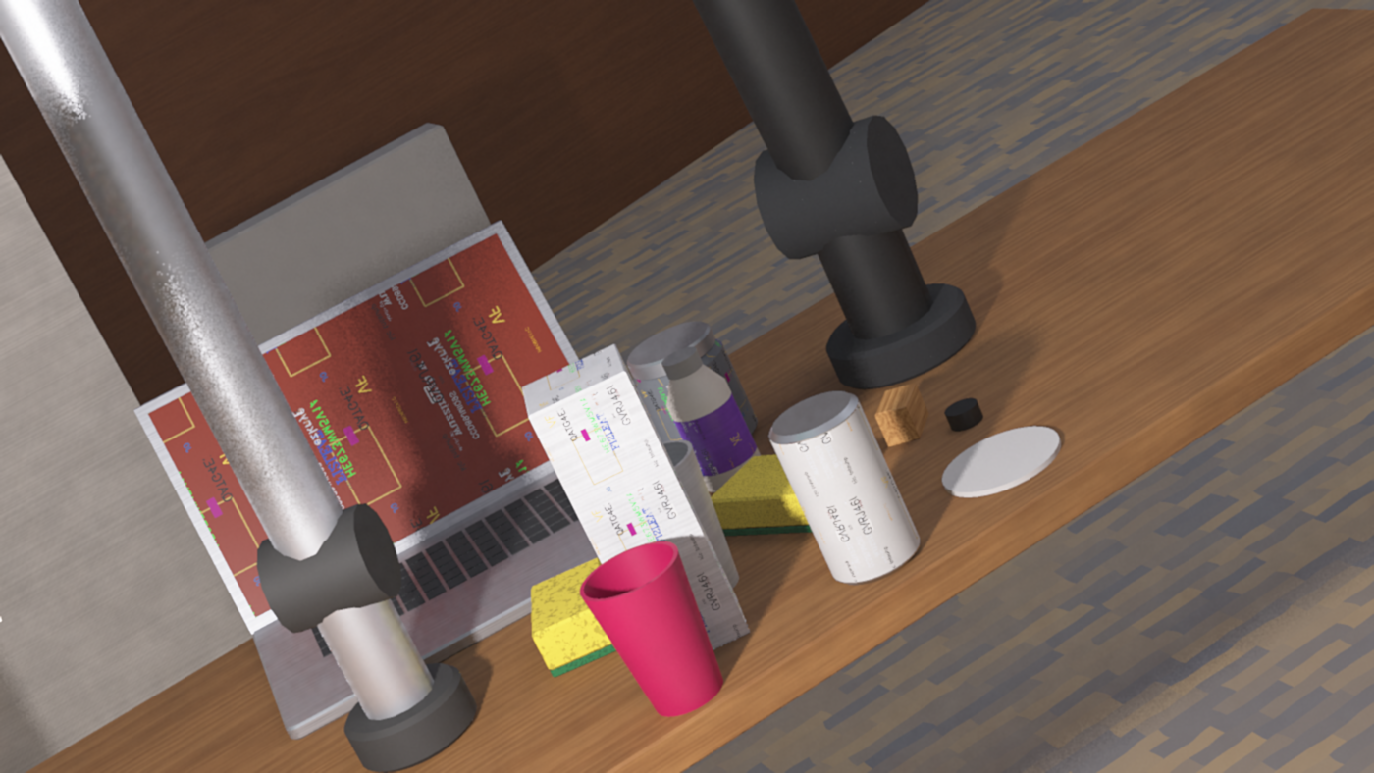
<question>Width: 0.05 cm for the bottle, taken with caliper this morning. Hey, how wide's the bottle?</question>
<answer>That 0.05 cm doesn't fit this picture. I'd estimate 0.05 m.</answer>
